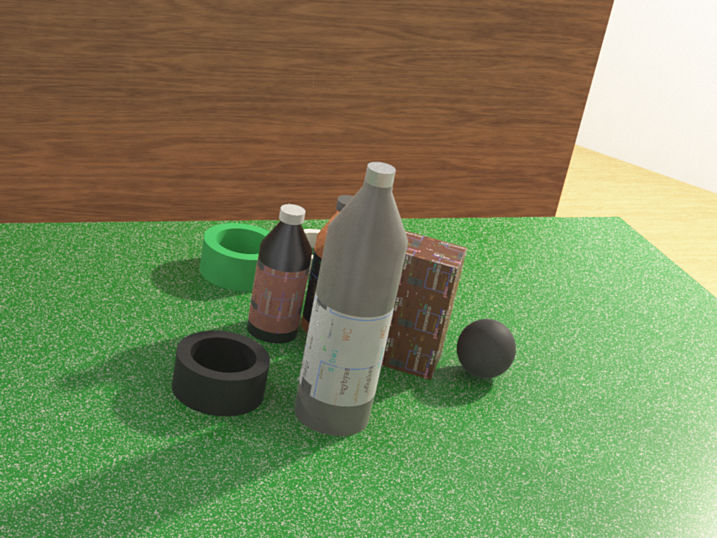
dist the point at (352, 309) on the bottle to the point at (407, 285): 0.19 m
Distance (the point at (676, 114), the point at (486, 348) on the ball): 3.38 m
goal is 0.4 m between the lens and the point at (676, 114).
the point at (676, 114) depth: 4.75 m
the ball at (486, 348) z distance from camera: 1.59 m
